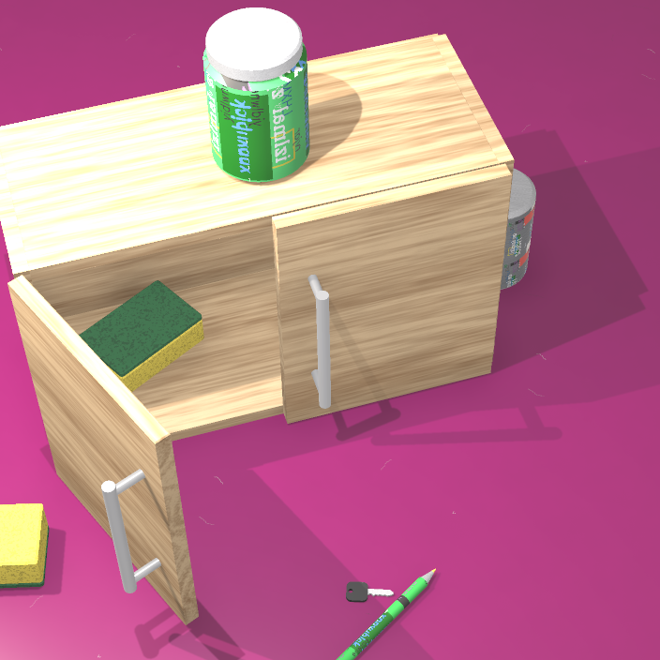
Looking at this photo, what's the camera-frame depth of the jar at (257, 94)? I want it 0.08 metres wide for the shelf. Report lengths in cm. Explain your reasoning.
Physical size: about 8.1 cm
Opposite edges: (206, 96), (307, 93)
Apparent size = sqrt((307 - 206)^2 + (96 - 93)^2) = 101 px
Focal length: about 1560 px
Depth = focal length * physical size / apparent size = 1560 * 8.1 / 101 = 125.1 cm
